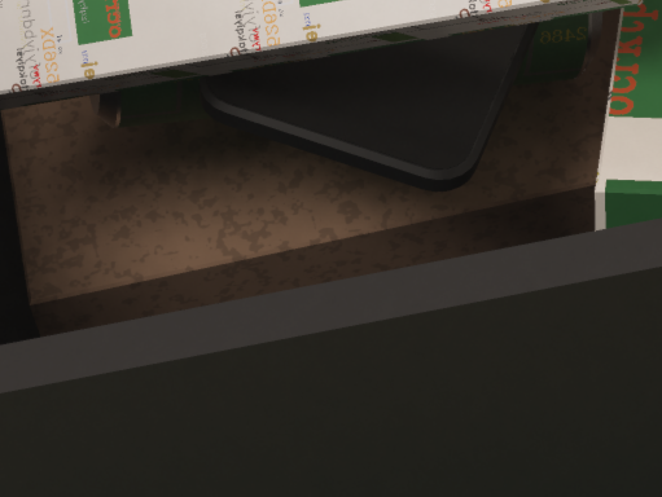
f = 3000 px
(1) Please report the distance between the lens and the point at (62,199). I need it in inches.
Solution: 32.4 inches.
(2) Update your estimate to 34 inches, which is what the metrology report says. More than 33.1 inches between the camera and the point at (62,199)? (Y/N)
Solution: Y.
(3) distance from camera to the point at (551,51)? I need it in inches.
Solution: 32.7 inches.
